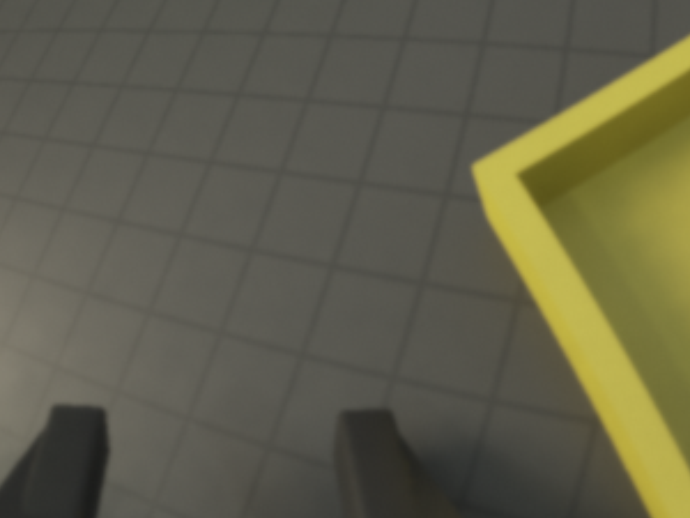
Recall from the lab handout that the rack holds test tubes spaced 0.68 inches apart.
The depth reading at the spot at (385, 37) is 6 inches.
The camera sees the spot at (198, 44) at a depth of 6 inches.
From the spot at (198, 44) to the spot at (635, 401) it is 5 inches.
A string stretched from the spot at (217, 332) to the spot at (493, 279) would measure 2 inches.
